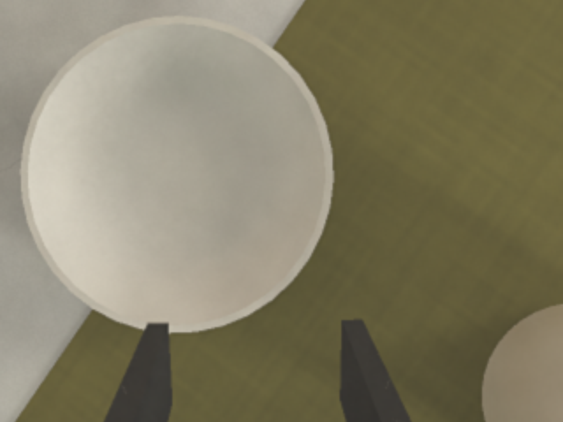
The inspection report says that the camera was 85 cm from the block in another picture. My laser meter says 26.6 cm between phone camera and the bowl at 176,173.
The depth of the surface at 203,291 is 25.5 cm.
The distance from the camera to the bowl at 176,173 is 26.6 cm.
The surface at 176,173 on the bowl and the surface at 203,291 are 5.3 cm apart.
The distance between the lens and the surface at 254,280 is 25.1 cm.
